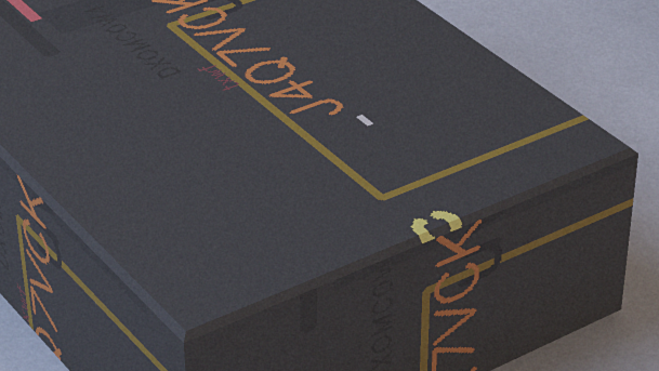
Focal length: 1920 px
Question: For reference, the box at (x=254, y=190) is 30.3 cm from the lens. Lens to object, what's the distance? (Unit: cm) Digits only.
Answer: 30.3

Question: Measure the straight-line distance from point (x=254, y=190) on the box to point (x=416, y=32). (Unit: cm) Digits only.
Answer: 5.6

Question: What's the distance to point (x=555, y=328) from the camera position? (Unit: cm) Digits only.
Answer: 32.4

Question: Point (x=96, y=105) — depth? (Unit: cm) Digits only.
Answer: 32.4

